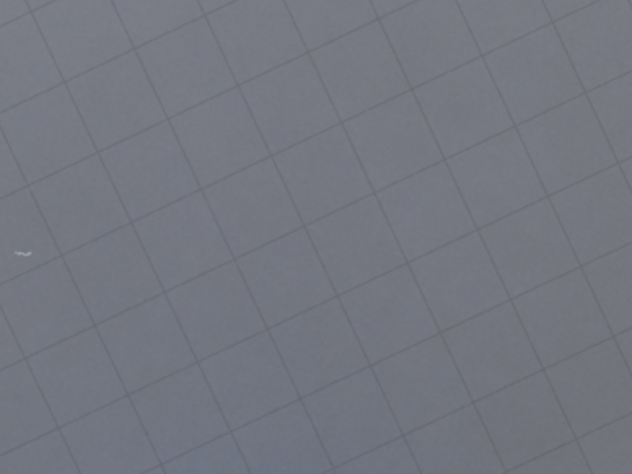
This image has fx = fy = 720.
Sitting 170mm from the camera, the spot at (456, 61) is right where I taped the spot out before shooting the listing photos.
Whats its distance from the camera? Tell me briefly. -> 170mm from the camera.
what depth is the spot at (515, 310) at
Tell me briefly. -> Depth: 171mm.
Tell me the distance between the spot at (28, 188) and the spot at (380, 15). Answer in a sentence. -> It comes to 90mm.
